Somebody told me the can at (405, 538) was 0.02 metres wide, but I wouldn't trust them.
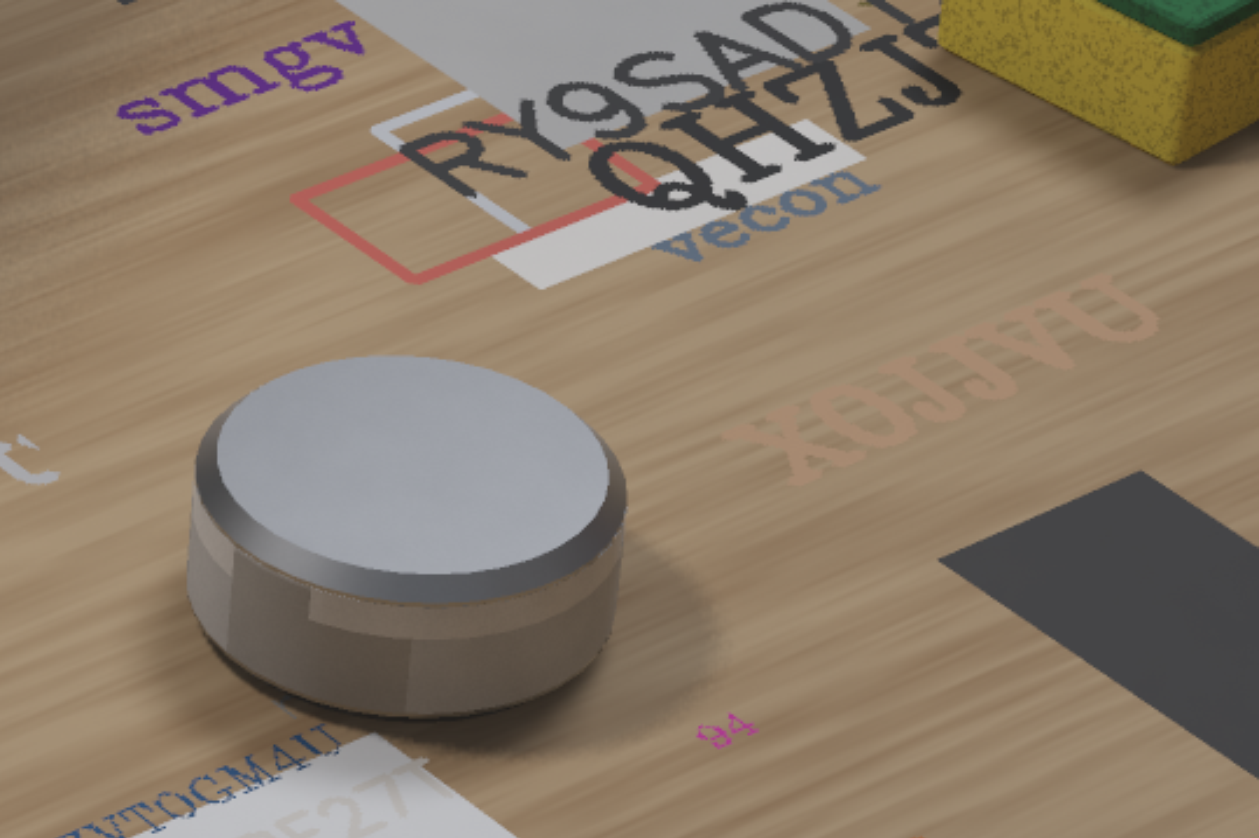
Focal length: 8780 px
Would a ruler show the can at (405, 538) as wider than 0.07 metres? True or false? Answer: True.
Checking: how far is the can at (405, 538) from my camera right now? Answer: 1.7 metres.
